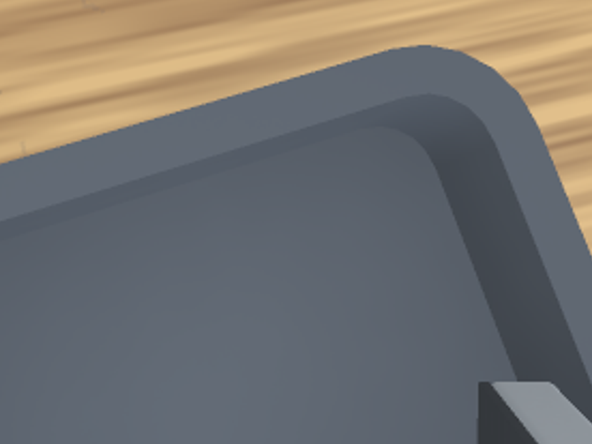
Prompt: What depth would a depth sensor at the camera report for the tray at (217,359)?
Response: 0.14 m

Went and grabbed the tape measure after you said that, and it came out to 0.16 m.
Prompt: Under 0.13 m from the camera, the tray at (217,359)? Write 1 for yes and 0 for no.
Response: 0

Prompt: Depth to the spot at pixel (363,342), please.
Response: 0.17 m

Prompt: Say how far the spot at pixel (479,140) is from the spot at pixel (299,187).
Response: 0.04 m

